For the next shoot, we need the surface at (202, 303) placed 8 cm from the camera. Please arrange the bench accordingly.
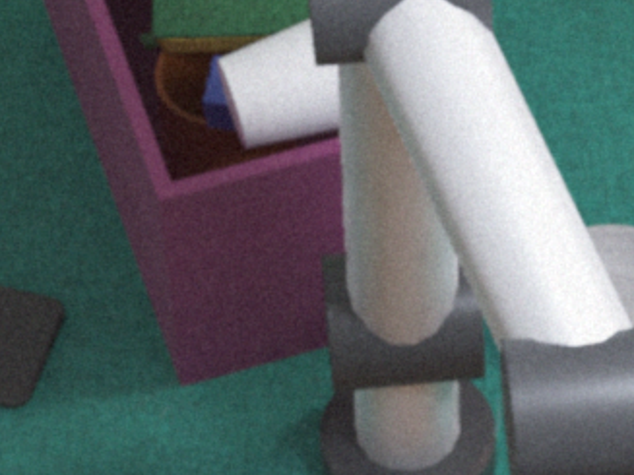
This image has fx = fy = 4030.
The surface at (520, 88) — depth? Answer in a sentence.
That's 236 cm.
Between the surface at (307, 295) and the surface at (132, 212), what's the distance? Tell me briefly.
roughly 11 cm
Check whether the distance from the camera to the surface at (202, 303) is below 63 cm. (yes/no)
No.
